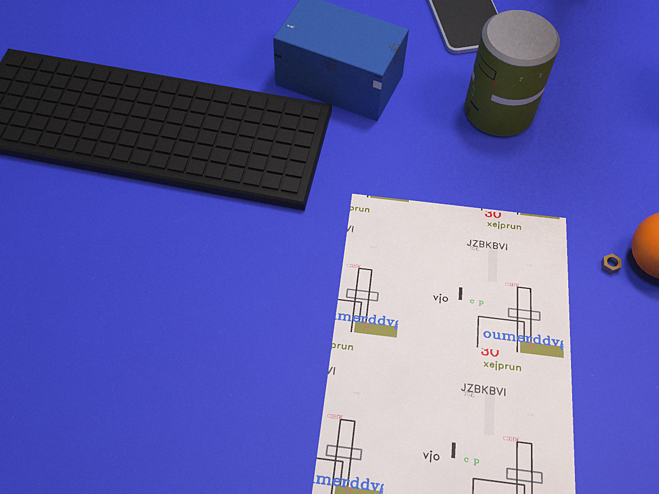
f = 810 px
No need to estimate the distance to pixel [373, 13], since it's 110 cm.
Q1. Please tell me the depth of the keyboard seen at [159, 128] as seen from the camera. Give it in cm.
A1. The camera is 96.1 cm from the keyboard seen at [159, 128].

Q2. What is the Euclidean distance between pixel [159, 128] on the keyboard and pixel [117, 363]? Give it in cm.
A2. Straight line: 29.4 cm.

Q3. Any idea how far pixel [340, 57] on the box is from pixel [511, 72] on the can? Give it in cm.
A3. I get 19.7 cm.

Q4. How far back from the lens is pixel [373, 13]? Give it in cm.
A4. Based on your figure, 110 cm.

